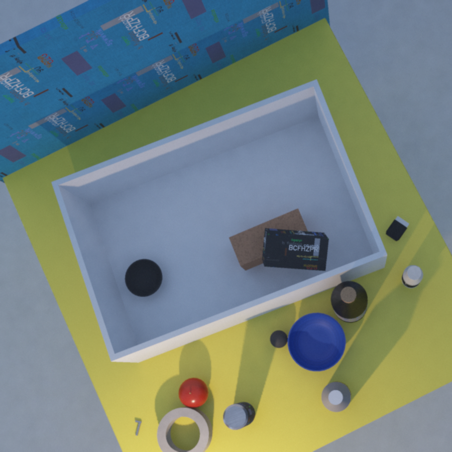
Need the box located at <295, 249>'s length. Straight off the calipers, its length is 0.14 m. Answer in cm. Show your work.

Actual span = 14.0 cm (given)
No estimate is needed, so the answer is 14.0 cm.
